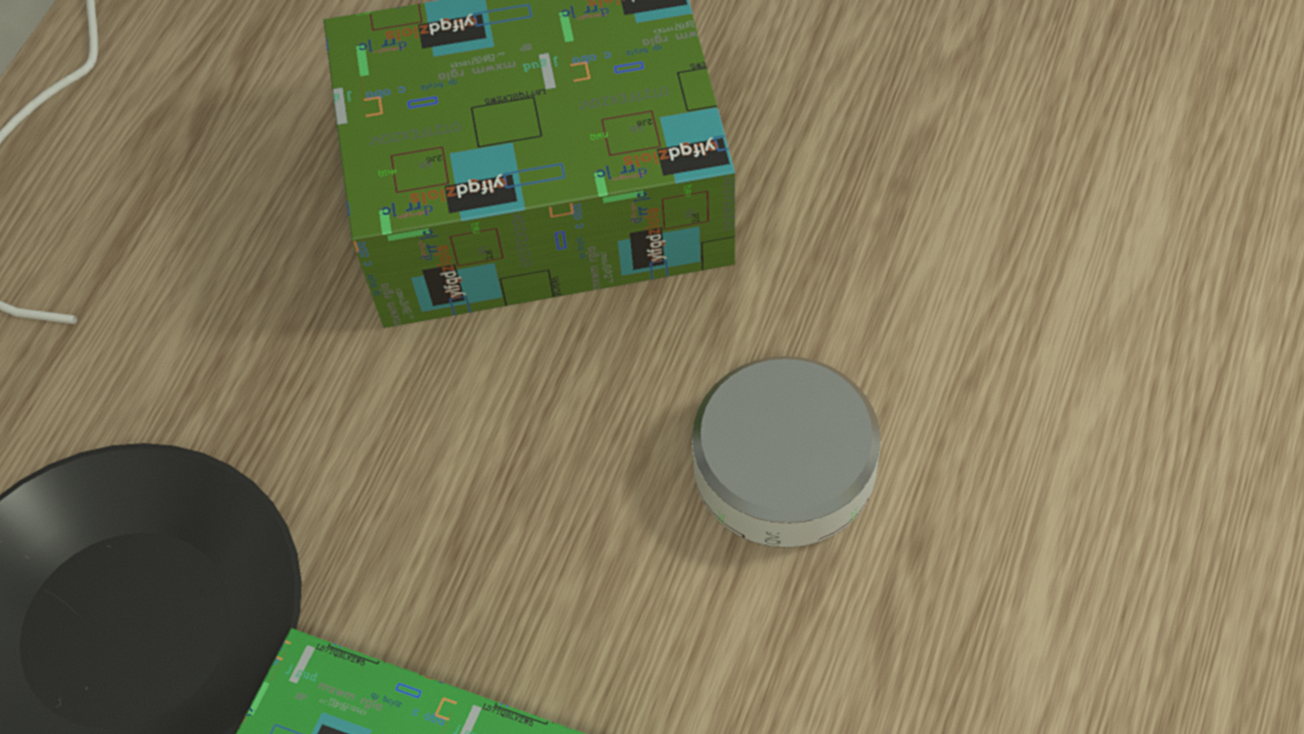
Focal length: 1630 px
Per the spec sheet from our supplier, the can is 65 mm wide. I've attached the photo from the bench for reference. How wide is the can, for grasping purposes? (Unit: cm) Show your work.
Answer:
Physical size = 6.5 cm, as given
No estimate is needed, so the answer is 6.5 cm.
